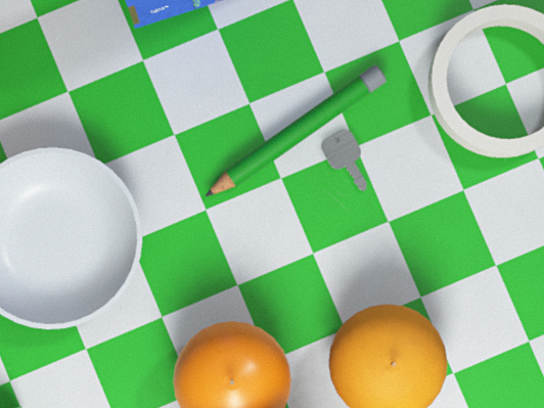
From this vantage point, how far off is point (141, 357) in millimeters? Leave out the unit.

1072

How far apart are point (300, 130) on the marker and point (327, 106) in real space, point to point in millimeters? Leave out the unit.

23

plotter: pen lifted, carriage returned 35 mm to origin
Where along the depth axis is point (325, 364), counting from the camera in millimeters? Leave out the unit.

1074

